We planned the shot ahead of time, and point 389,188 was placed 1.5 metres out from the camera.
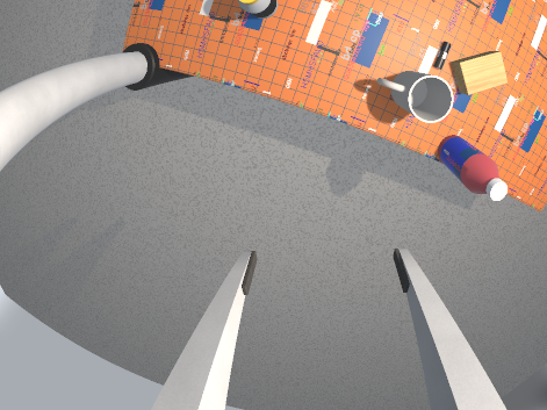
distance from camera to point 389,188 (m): 1.5
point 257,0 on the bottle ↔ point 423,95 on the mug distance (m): 0.311
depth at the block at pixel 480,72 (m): 0.342
